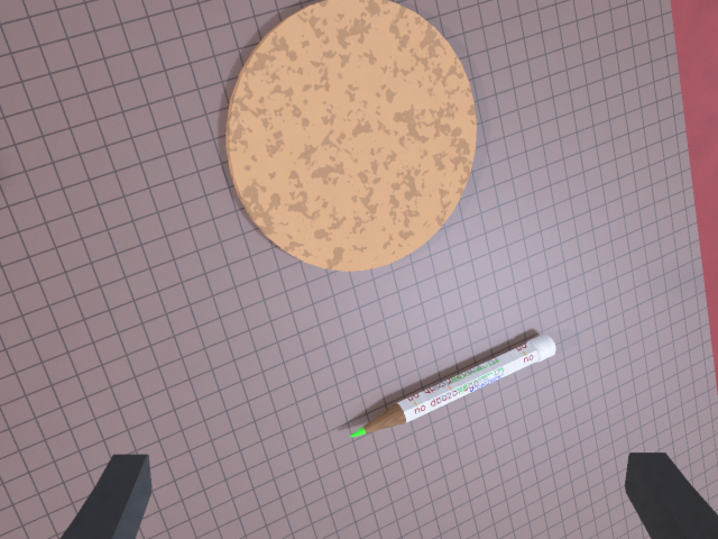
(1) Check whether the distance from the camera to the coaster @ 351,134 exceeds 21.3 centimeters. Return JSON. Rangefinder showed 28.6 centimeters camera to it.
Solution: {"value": true}
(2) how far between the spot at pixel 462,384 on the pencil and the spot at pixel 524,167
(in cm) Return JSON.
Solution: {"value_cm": 9}
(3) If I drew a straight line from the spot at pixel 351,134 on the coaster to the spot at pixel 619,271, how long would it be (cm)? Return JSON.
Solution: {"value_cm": 14.5}
